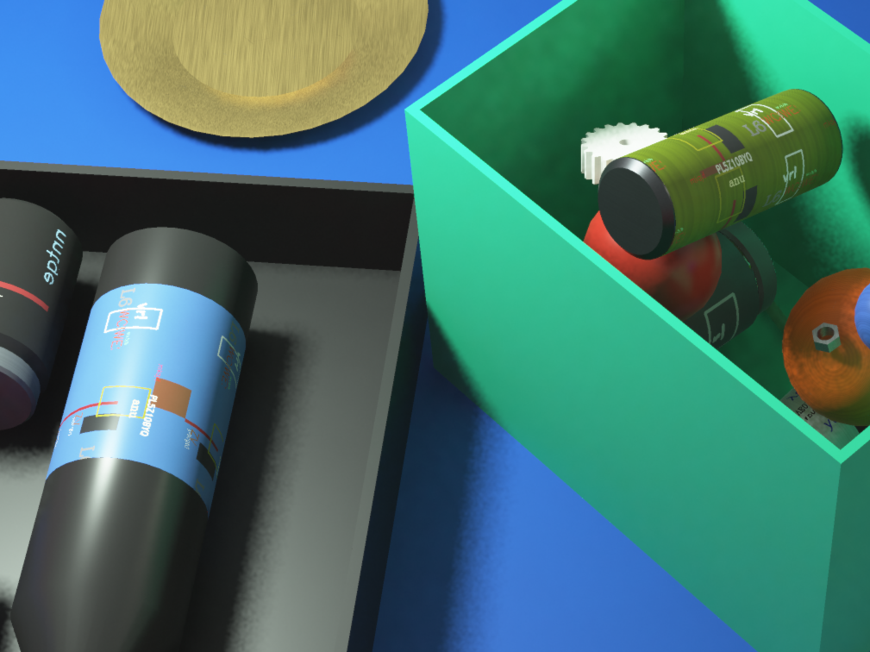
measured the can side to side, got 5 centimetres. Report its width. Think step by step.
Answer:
Actual size = 5.0 cm, as given
There's nothing to calculate: the width is 5.0 cm.
